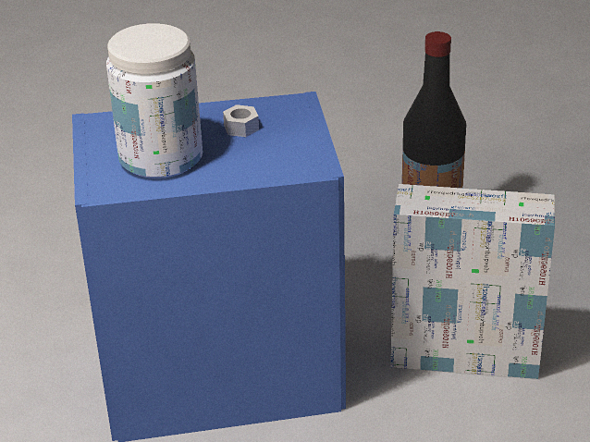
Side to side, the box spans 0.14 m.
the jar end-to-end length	0.12 m
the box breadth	0.14 m
